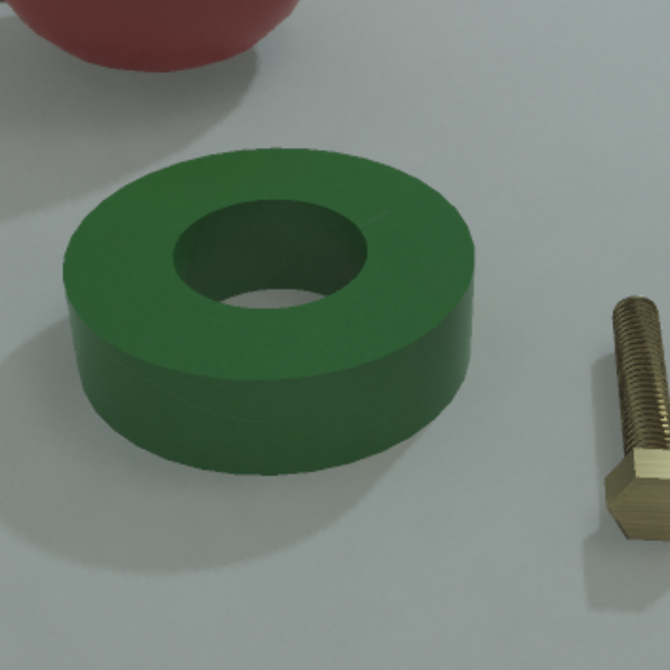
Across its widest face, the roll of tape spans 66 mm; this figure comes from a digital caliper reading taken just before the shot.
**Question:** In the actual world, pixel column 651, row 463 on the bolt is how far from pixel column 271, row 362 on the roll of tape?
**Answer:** 60 mm.

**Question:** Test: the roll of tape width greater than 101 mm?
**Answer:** No.

